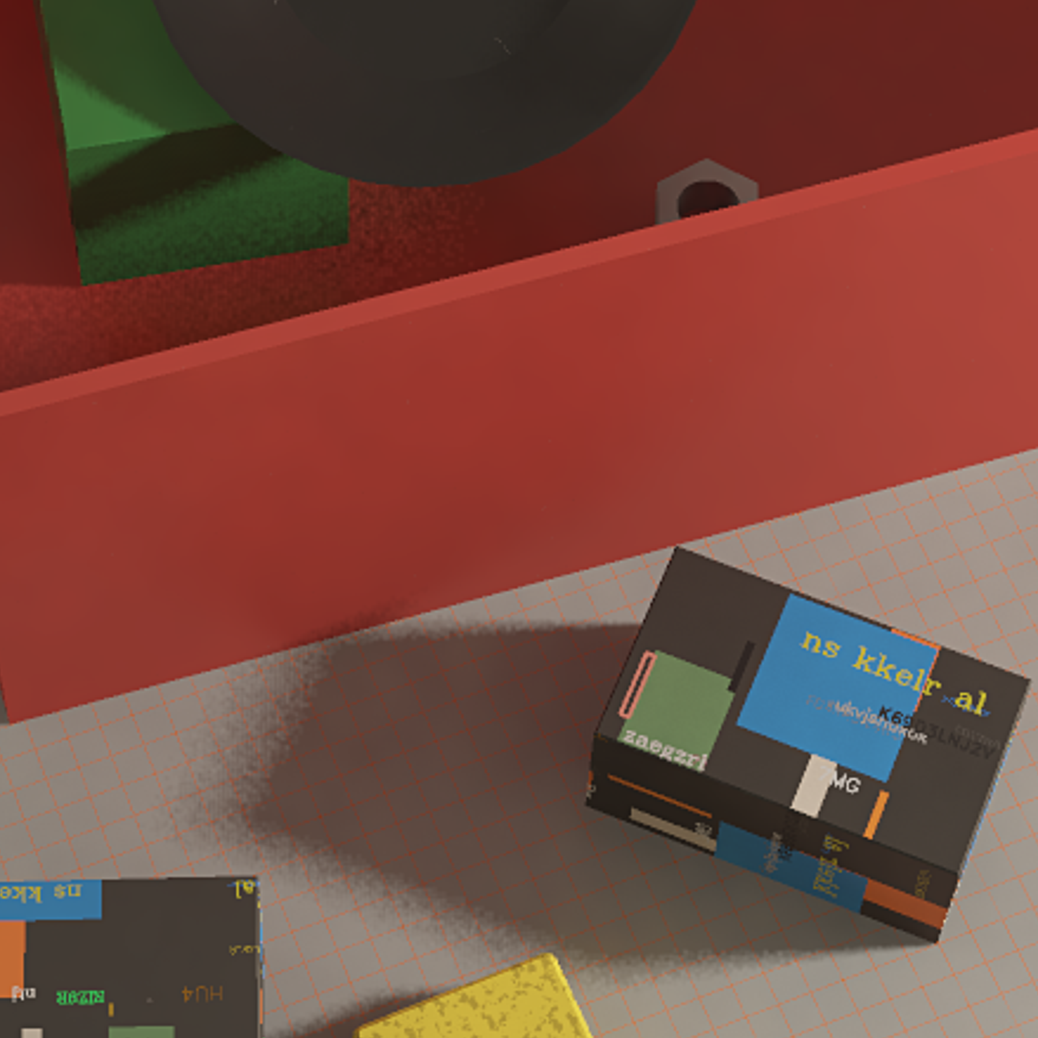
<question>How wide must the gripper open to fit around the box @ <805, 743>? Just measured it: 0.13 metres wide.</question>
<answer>For the box @ <805, 743>, the width is 0.13 metres.</answer>
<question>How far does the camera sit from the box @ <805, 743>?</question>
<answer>The camera sees the box @ <805, 743> at a depth of 1.3 metres.</answer>
